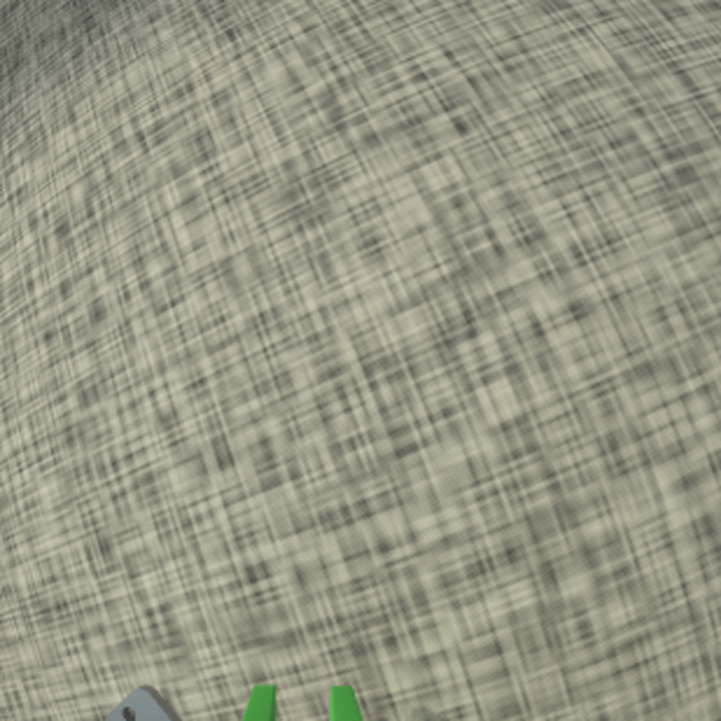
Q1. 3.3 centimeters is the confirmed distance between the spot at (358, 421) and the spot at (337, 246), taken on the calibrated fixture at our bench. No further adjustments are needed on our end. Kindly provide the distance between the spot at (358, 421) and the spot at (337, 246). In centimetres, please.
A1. 3.3

